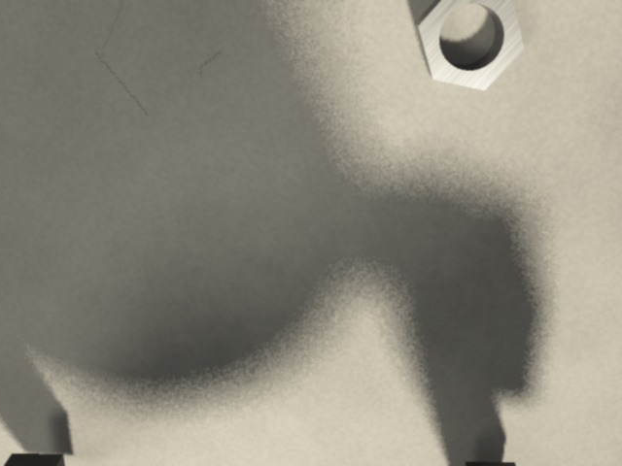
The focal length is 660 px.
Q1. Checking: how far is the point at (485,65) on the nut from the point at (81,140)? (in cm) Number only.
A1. 6.2

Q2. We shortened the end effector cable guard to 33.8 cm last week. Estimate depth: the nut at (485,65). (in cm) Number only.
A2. 9

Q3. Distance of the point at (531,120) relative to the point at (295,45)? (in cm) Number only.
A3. 3.7

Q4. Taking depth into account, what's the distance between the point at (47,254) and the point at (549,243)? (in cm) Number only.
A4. 8.3

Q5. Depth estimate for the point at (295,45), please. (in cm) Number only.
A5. 9.6

